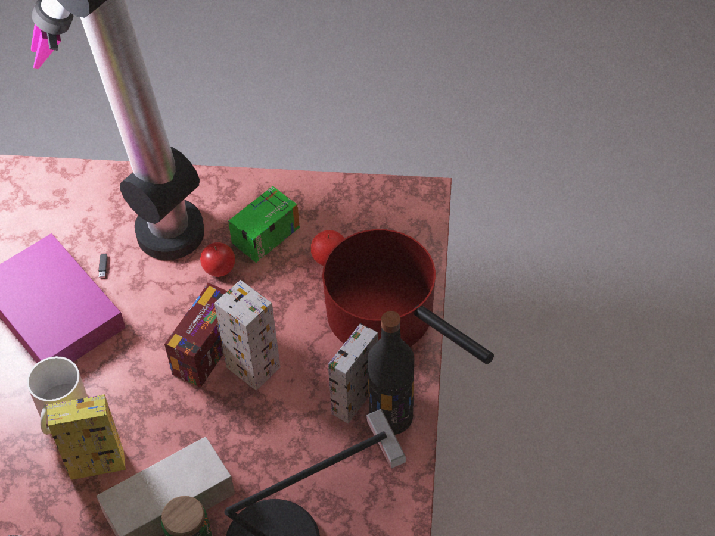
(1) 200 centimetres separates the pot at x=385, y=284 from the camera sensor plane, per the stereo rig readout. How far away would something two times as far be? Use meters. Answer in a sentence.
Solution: It works out to 4 m.
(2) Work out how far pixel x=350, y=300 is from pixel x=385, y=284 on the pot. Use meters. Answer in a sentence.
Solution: The 3D distance between pixel x=385, y=284 on the pot and pixel x=350, y=300 comes to 0.06 m.
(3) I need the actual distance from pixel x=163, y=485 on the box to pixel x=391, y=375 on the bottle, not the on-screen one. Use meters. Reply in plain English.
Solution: Straight-line distance, pixel x=163, y=485 on the box to pixel x=391, y=375 on the bottle: 0.33 m.
